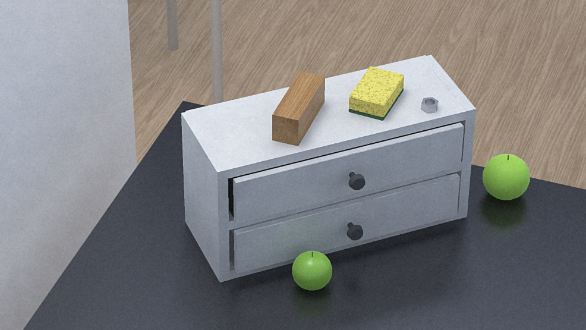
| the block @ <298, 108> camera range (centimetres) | 289 |
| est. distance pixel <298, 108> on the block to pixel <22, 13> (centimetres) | 47 |
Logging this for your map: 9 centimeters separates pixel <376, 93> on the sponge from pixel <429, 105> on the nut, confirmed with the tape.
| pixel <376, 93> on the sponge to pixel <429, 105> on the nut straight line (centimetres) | 9 |
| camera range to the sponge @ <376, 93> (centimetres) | 294 |
